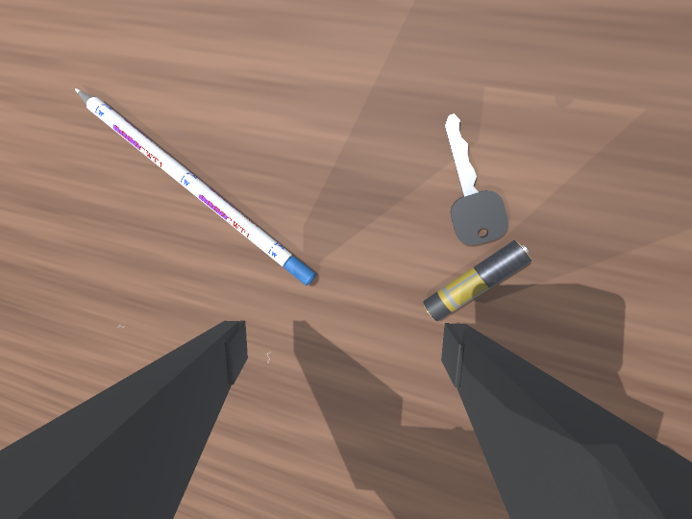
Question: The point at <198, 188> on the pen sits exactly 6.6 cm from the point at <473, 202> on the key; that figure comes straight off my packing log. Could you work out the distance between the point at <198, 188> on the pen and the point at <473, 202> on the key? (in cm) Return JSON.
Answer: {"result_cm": 6.6}

